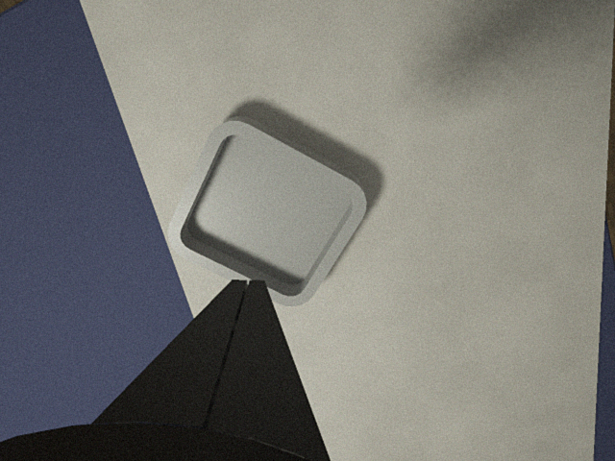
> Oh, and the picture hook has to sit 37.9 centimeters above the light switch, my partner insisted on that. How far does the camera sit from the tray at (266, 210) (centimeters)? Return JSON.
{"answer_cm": 25.7}
